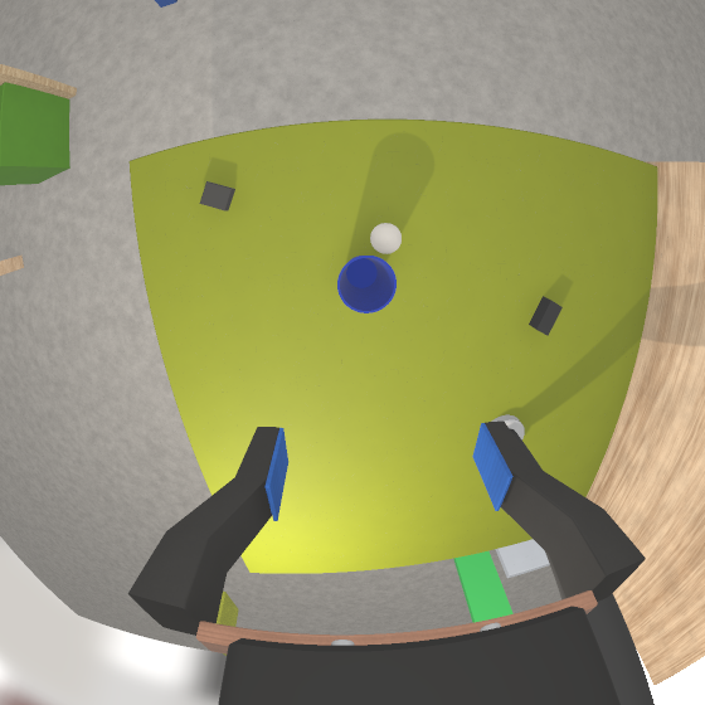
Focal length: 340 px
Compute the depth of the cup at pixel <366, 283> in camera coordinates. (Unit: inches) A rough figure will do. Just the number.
19
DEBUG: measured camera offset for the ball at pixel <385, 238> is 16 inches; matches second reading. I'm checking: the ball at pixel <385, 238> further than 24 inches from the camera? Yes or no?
no
